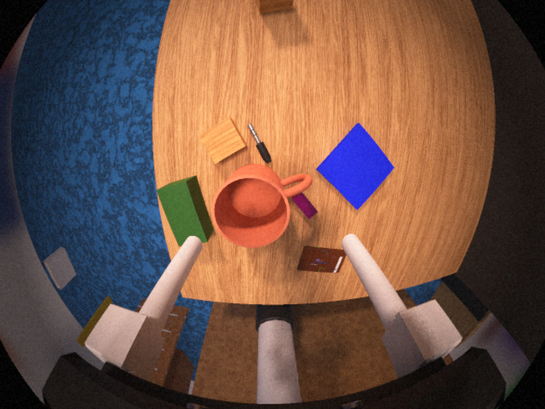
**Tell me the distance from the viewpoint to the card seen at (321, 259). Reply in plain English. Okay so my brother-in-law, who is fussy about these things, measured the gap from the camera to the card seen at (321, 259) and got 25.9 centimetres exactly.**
Seen from the camera, the card seen at (321, 259) lies at a depth of 25.9 centimetres.

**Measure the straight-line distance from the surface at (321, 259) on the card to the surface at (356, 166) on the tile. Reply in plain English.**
The Euclidean distance from the surface at (321, 259) on the card to the surface at (356, 166) on the tile measures 13.8 centimetres.

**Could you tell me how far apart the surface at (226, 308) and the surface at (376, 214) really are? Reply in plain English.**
As the crow flies, the surface at (226, 308) to the surface at (376, 214) is 48.6 centimetres.

